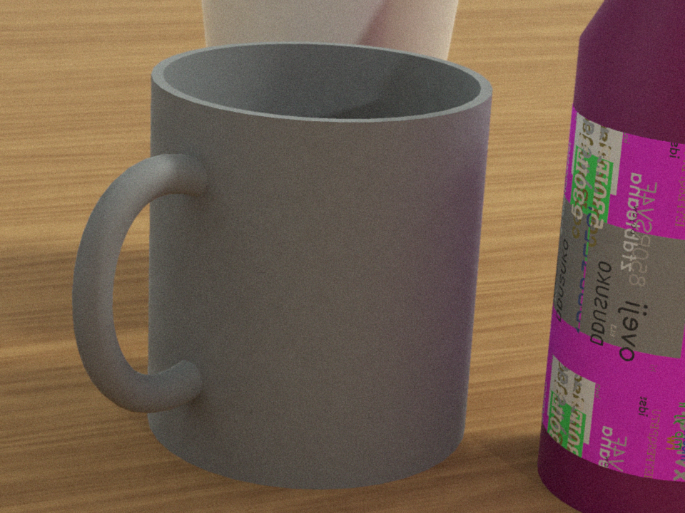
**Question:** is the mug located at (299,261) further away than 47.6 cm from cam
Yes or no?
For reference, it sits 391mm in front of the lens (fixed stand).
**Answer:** No.

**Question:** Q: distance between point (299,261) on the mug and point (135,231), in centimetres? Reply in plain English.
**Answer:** It comes to 21.1 cm.

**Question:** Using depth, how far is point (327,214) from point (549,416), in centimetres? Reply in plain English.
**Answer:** Straight line: 8 cm.

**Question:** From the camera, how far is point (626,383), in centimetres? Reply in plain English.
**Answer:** 39 cm from the camera.

